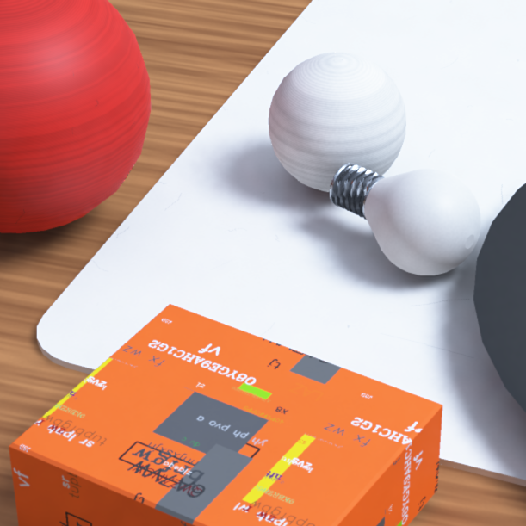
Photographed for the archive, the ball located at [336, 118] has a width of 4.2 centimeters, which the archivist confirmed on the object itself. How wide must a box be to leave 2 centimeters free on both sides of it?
Going by the figure you gave, it's 8.2 centimeters.
